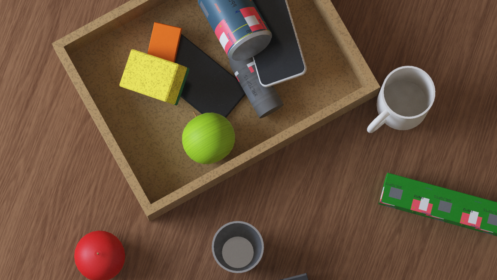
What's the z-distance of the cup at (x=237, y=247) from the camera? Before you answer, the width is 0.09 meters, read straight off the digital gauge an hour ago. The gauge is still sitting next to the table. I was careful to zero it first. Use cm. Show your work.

Physical size = 9.0 cm (from the question)
Edges: (211, 247), (263, 247)
Size in the image = 263 − 211 = 52 px
Focal length ≈ 1990 px
Depth = focal length × physical size ÷ size in the image = 1990 × 9.0 ÷ 52 = 344.4 cm
